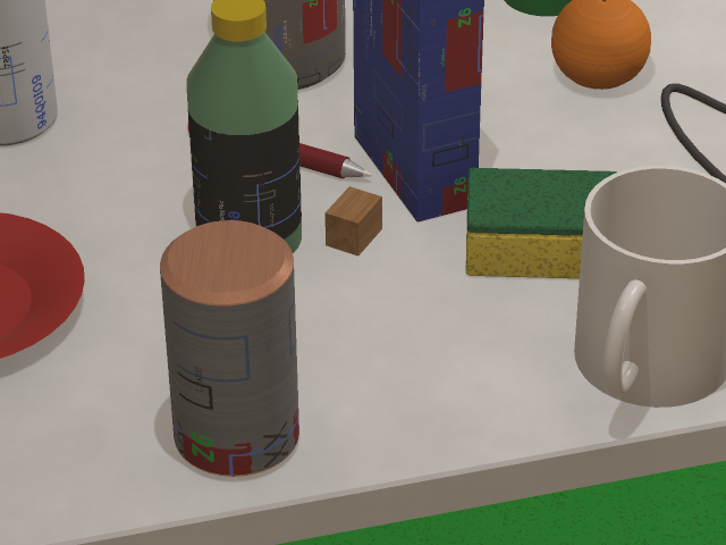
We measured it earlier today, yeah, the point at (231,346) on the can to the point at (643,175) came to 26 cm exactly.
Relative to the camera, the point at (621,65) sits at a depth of 137 cm.
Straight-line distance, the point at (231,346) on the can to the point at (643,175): 26 cm.
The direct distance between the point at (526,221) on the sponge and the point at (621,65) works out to 19 cm.
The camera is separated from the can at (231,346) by 106 cm.
